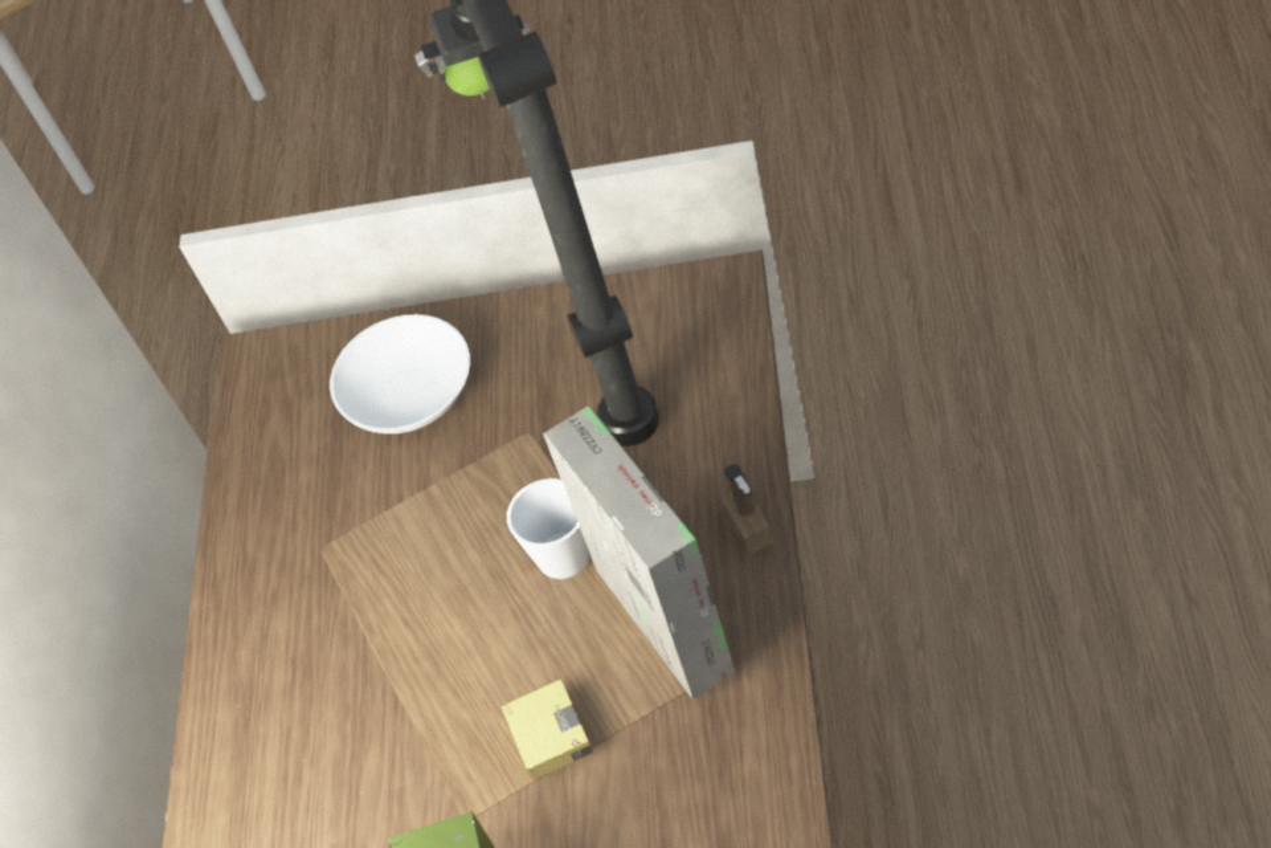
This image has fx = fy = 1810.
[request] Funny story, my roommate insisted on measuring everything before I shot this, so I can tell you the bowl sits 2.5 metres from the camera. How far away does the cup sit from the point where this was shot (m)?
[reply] 2.28 metres
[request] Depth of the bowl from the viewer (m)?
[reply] 2.5 metres
